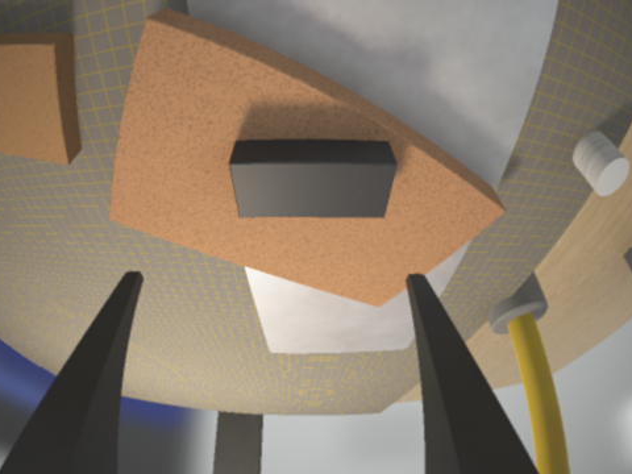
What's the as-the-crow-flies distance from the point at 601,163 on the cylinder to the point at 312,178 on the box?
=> 0.214 m
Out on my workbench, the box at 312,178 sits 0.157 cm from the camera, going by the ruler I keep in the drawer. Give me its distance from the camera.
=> About 0.157 m, going by the photo. Is 0.157 cm a typo?
